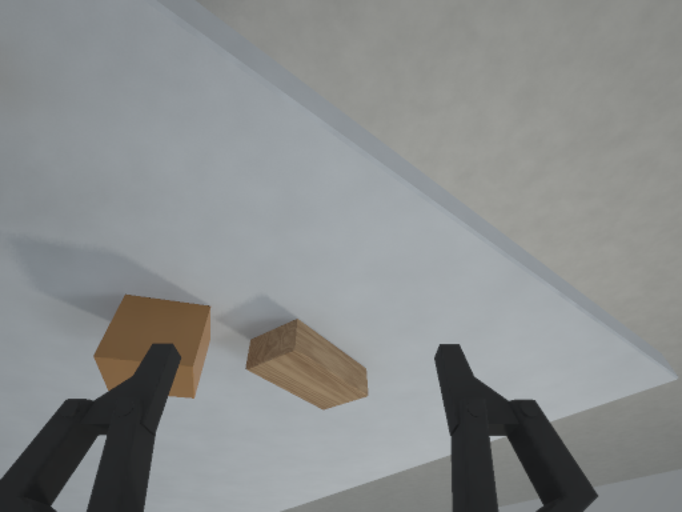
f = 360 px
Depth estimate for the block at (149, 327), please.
22.8 cm.
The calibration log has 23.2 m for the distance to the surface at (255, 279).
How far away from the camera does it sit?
About 23.2 cm, going by the photo. Is 23.2 m a typo?
